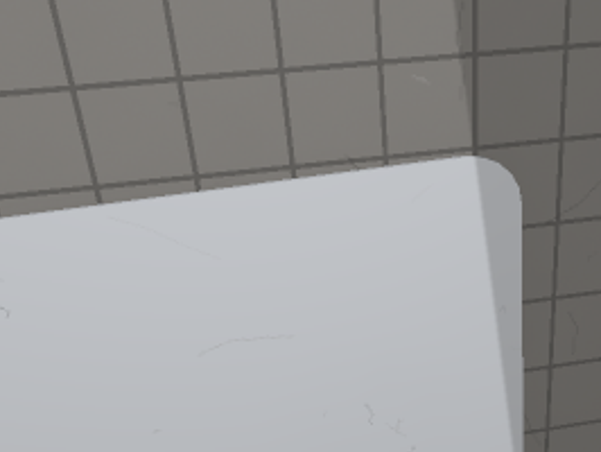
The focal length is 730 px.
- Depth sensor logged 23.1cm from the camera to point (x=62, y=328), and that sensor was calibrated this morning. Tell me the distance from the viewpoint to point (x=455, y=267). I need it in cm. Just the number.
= 23.2
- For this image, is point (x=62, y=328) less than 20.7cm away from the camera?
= no
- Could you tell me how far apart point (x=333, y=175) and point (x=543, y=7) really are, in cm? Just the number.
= 7.8
